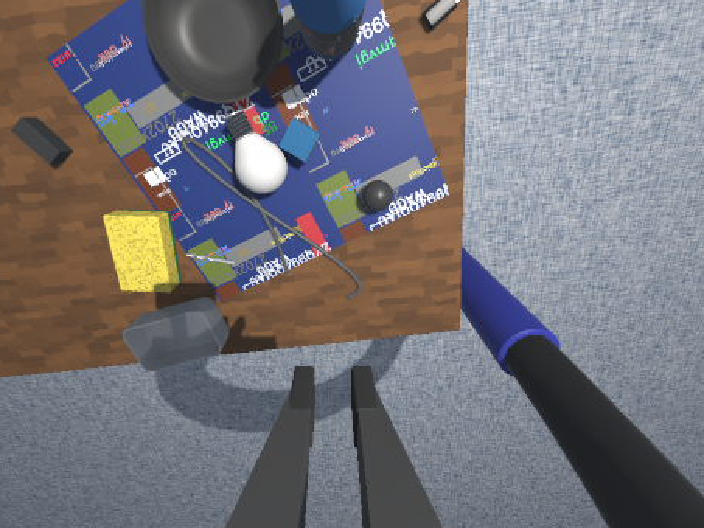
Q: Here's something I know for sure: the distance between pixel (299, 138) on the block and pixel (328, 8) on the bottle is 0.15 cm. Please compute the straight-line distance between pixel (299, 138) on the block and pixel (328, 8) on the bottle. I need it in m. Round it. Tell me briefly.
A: Roughly 0.15m. The 0.15 cm figure must have the wrong number or unit.
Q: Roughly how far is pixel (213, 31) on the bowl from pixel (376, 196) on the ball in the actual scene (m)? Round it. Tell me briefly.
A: It's about 0.24m.
